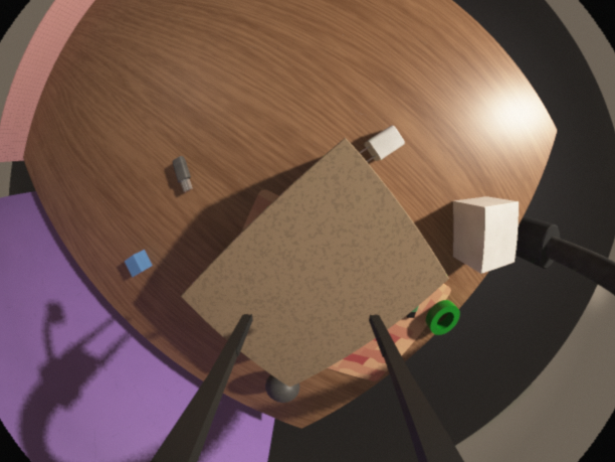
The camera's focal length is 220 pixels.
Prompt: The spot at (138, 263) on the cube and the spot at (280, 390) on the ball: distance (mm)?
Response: approximately 288 millimeters

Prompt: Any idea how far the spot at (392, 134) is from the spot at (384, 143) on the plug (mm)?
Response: approximately 15 millimeters

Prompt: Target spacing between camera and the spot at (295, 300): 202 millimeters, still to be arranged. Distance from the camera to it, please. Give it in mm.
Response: approximately 197 millimeters

